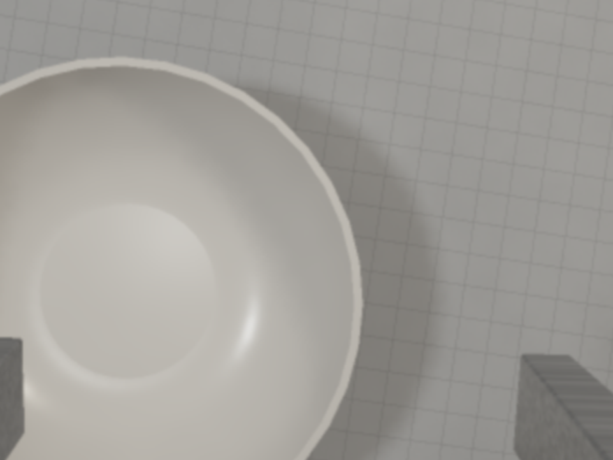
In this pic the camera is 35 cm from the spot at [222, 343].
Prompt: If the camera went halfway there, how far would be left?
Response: It works out to 17.5 cm.

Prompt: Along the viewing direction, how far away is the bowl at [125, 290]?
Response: 34.5 cm from the camera.

